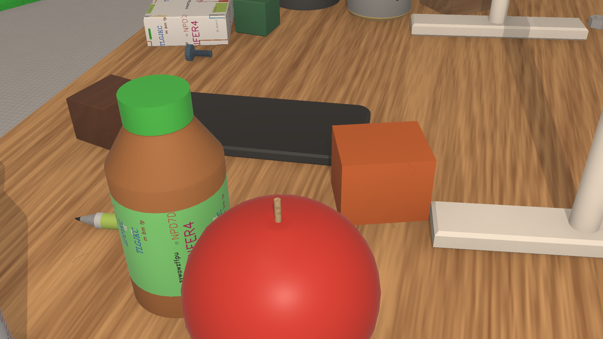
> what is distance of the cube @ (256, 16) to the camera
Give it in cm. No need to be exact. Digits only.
57
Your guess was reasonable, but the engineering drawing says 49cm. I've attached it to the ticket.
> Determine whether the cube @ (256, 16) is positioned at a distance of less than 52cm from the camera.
Yep.
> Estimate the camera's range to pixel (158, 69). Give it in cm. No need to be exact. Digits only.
45
